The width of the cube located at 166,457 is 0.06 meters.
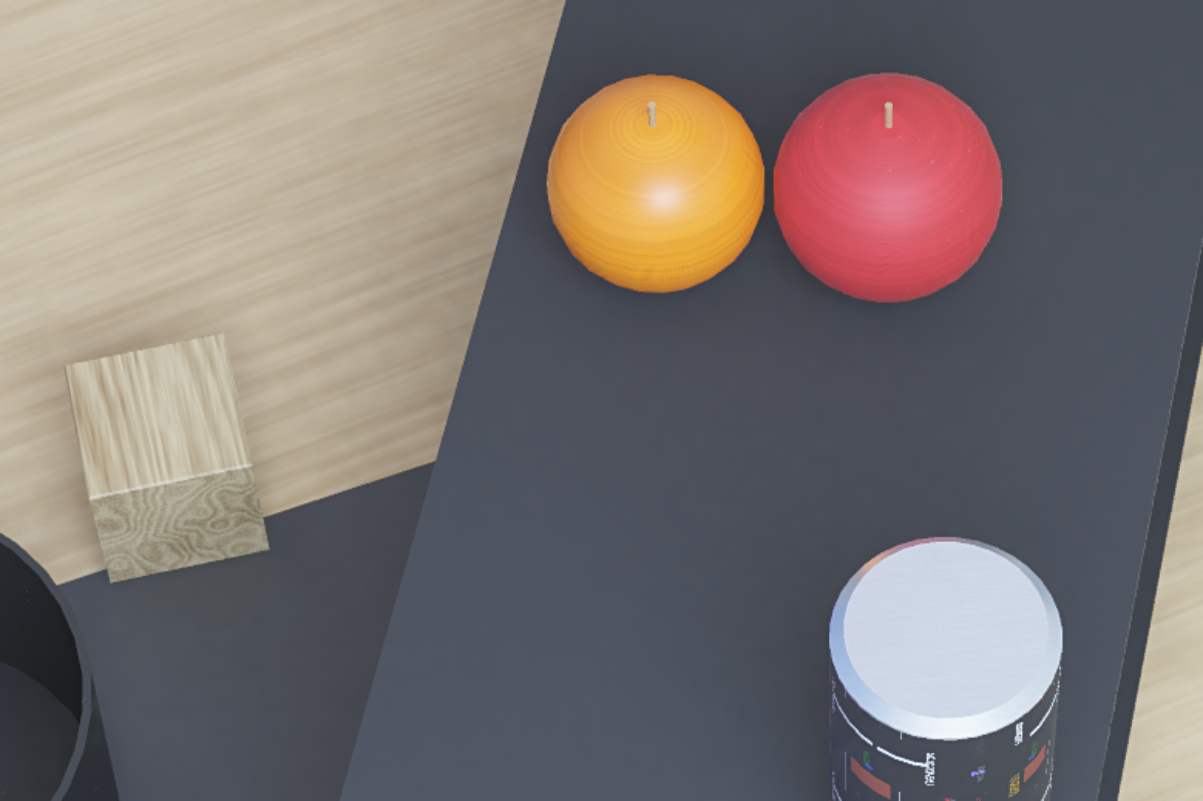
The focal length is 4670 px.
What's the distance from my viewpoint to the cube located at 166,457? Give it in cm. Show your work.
Physical size = 6.0 cm, as given
Opposite edges: (85, 474), (245, 441)
Apparent size = sqrt((245 - 85)^2 + (474 - 441)^2) = 163 px
Distance from the camera = focal length * physical size / apparent size = 4670 * 6.0 / 163 = 171.9 cm
